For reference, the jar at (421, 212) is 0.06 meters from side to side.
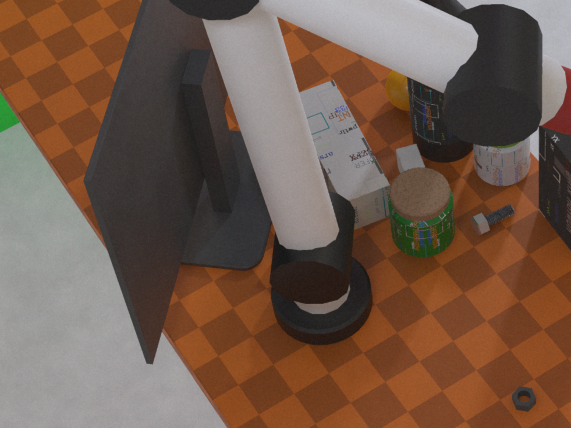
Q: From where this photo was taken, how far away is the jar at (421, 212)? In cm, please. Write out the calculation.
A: Physical span = 6.0 cm (from the question)
Edges: (389, 215), (453, 208)
Span in pixels = sqrt((453 - 389)^2 + (215 - 208)^2) = 64 px
Focal length ≈ 1790 px
Distance = focal length * physical span / span in pixels = 1790 * 6.0 / 64 = 167.8 cm
